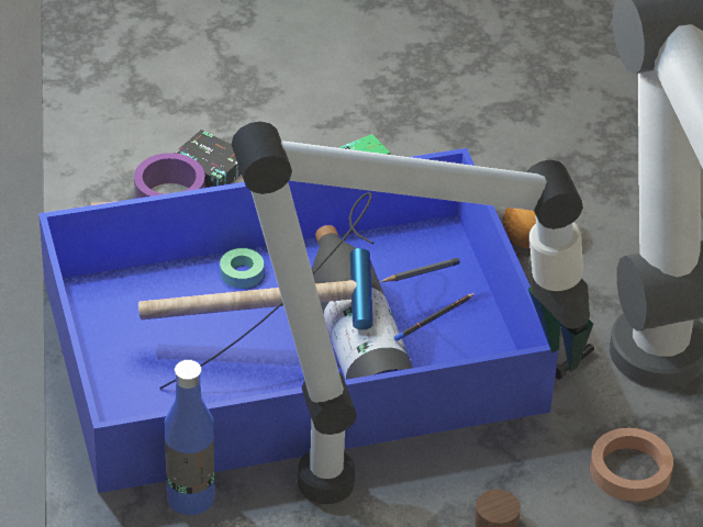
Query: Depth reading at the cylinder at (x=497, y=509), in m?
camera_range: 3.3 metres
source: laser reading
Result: 3.3
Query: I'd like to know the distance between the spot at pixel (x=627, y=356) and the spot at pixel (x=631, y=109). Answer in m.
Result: 0.62
